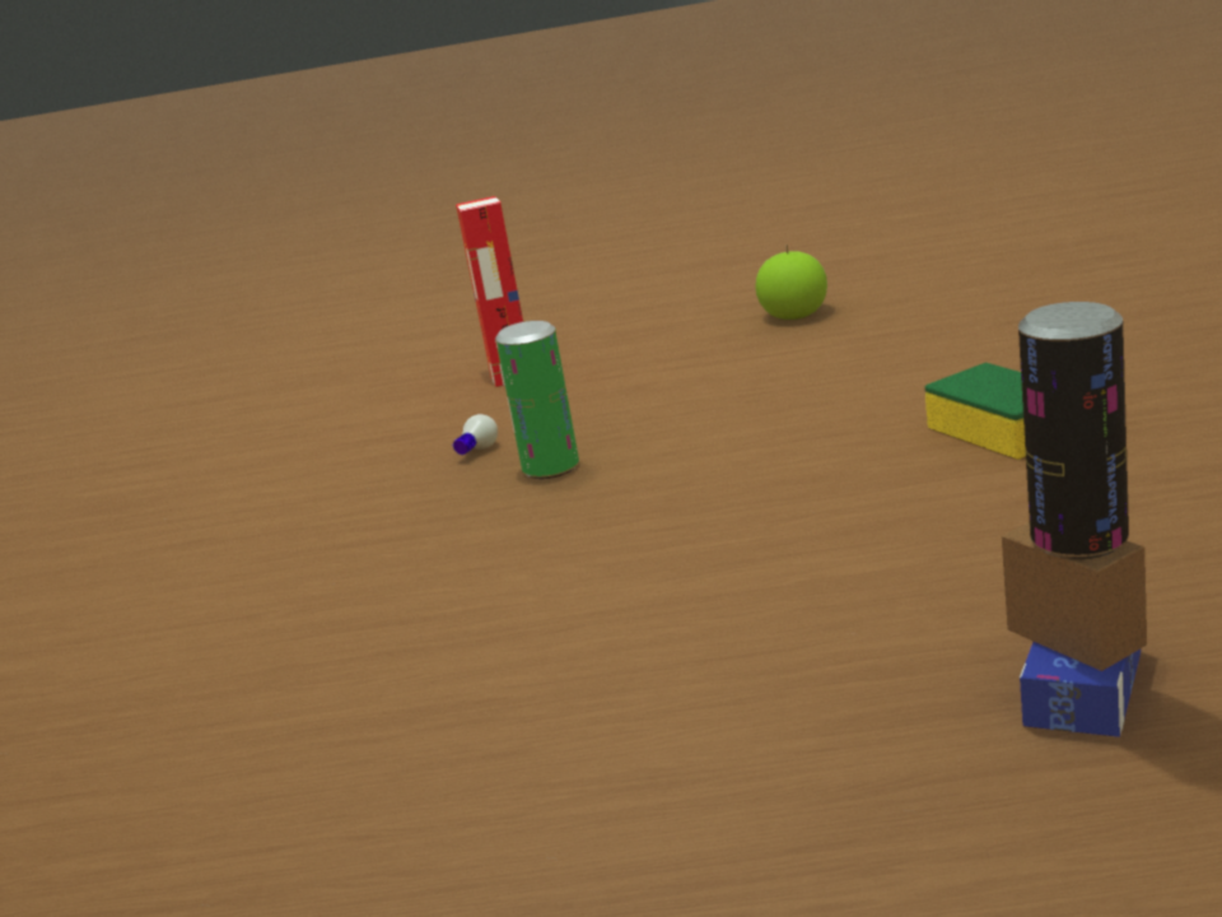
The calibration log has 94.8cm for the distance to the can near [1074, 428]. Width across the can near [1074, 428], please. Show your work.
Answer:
Depth ≈ 94.8 cm (from the question)
Edge pixels: (1025, 432), (1125, 429)
Apparent size = √((1125 - 1025)² + (432 - 429)²) = 100 px
Focal length ≈ 1430 px
Real size = depth · apparent size / focal length = 94.8 · 100 / 1430 = 6.6 cm
